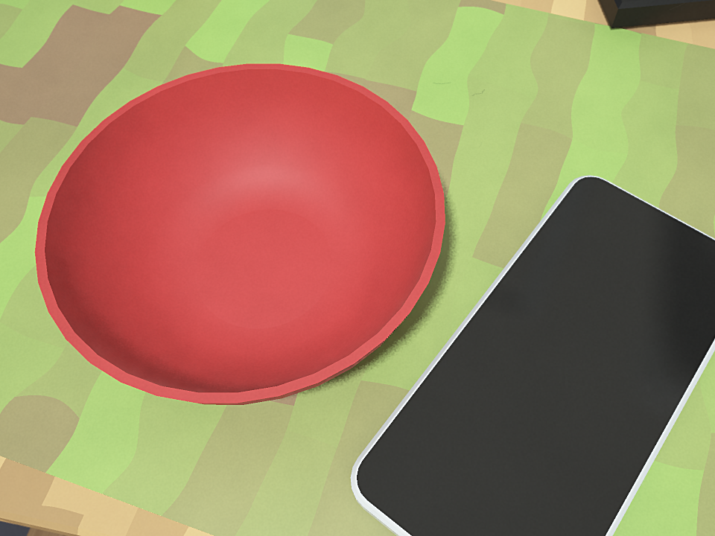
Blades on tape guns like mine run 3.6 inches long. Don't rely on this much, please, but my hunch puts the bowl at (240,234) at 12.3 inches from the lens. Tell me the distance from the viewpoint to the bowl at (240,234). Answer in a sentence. I'd estimate 10.1 inches.
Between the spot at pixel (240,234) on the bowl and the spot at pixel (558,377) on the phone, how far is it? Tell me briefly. 5.1 inches or so.
